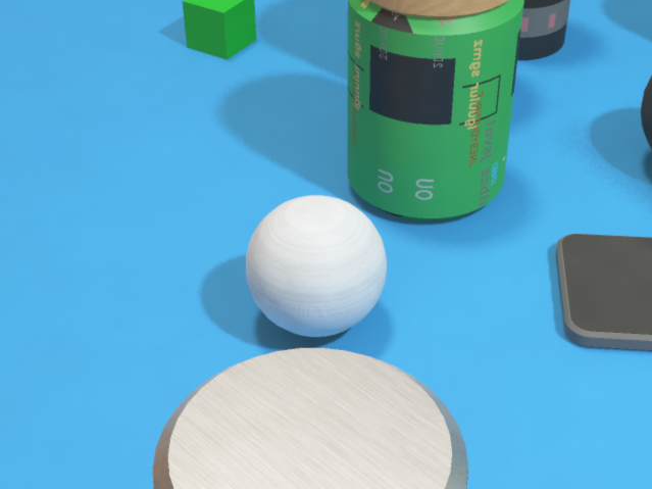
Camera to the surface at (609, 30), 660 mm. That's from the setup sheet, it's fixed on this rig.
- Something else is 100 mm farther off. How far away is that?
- 760 mm
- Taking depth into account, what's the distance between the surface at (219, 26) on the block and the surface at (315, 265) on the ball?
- 260 mm
